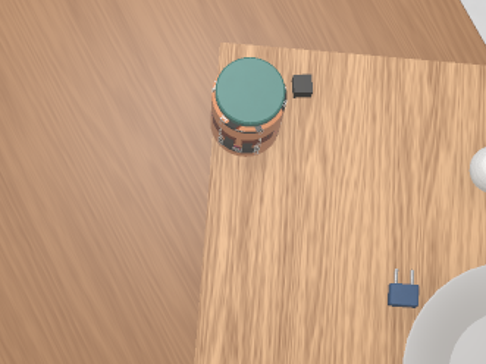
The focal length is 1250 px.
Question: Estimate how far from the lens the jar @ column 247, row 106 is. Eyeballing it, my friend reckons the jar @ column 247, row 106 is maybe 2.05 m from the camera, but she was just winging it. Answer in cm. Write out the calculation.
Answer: Actual size ≈ 7.9 cm
Edge pixels: (211, 97), (282, 115)
Size in the image = sqrt((282 - 211)^2 + (115 - 97)^2) = 73 px
Depth = focal length * actual size / size in the image = 1250 * 7.9 / 73 = 135.3 cm
